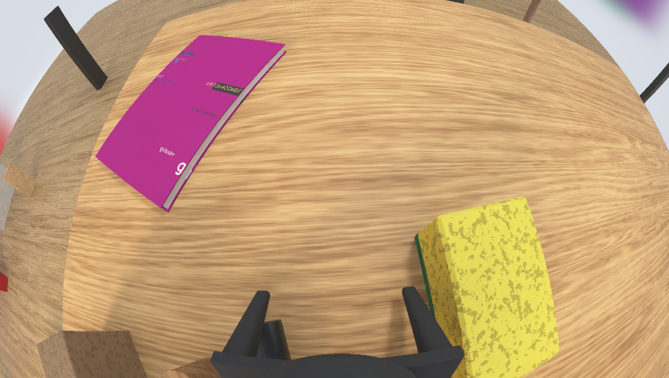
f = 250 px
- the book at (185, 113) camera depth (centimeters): 18.2
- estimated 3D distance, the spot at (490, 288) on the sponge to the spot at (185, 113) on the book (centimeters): 24.4
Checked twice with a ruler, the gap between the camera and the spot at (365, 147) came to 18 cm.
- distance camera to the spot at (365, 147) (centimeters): 18
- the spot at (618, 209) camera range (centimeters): 15.5
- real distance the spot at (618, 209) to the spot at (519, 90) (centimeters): 18.6
